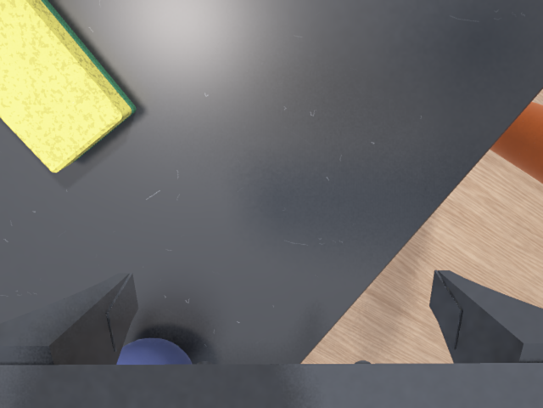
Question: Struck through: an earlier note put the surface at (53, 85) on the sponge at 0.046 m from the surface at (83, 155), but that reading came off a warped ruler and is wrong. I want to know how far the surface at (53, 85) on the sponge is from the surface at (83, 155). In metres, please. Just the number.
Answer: 0.052

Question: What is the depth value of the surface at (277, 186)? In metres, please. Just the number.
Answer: 0.26

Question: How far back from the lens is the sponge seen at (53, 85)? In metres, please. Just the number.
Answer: 0.22

